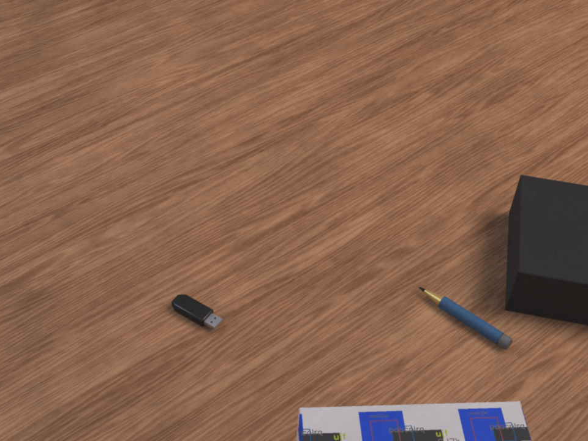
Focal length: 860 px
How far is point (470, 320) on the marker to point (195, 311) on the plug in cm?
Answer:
24.7
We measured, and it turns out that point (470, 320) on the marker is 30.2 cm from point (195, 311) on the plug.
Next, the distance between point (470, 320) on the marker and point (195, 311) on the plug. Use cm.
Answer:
30.2
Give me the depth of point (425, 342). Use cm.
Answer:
93.9
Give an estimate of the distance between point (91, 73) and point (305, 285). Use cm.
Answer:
50.8
